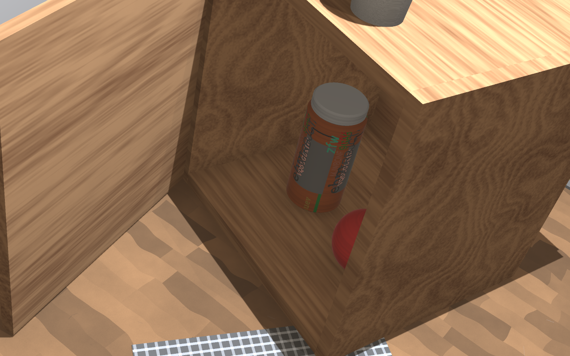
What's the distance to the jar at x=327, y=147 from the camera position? The camera is separated from the jar at x=327, y=147 by 34 inches.
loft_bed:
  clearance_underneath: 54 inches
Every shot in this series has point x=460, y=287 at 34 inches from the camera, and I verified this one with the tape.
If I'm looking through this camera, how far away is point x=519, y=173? The camera is separated from point x=519, y=173 by 29.6 inches.
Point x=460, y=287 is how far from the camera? The depth of point x=460, y=287 is 34 inches.
